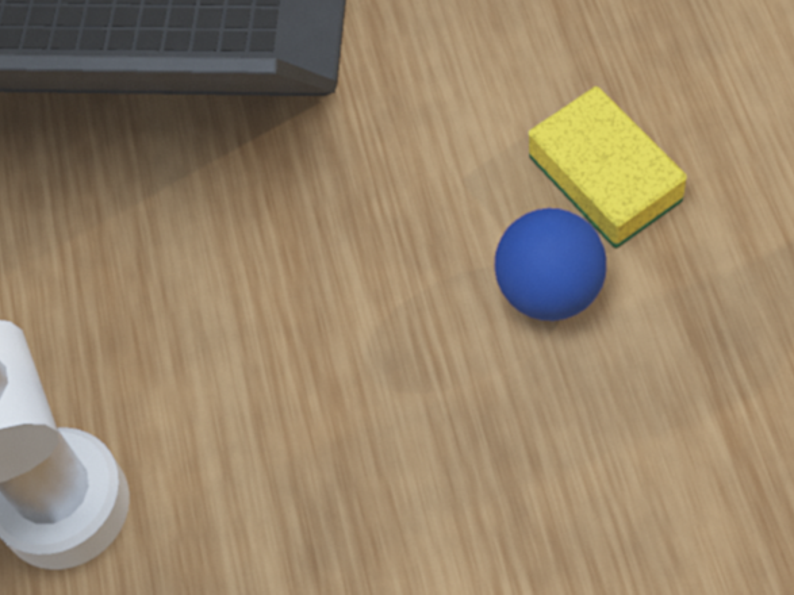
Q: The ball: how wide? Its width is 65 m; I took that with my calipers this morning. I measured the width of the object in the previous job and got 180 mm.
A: 65 m can't be right. It looks like about 65 mm.
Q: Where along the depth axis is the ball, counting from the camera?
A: About 879 mm.
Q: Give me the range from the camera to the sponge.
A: About 949 mm.
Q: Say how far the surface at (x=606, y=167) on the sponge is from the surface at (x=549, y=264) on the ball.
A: About 96 mm.
